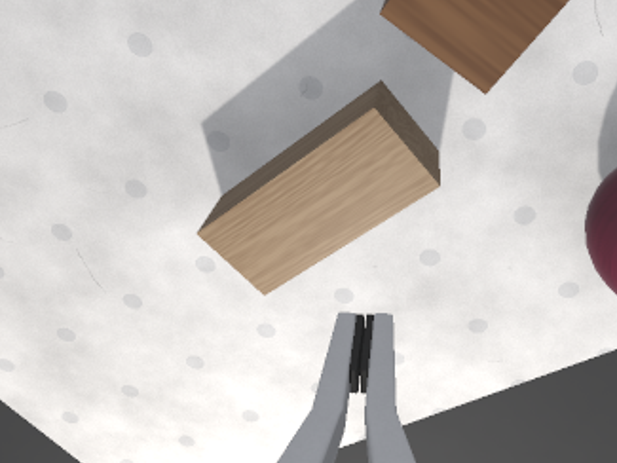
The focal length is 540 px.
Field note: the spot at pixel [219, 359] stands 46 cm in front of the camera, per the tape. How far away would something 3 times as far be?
138 cm.
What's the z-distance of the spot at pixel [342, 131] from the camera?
About 27.7 cm.
